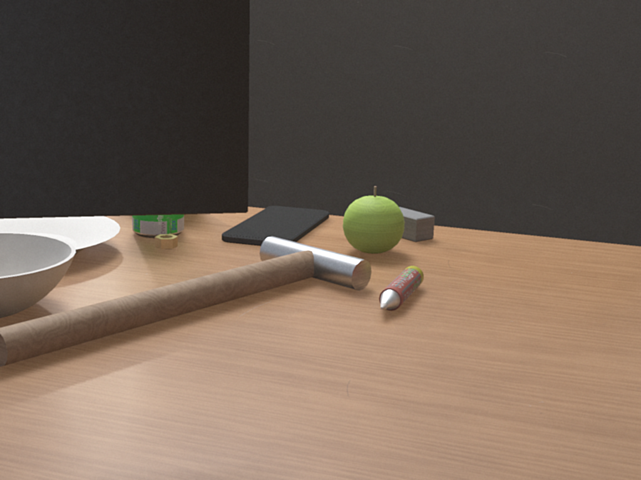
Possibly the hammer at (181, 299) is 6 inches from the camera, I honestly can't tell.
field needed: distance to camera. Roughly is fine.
28 inches.
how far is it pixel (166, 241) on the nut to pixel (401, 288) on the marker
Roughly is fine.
11 inches.
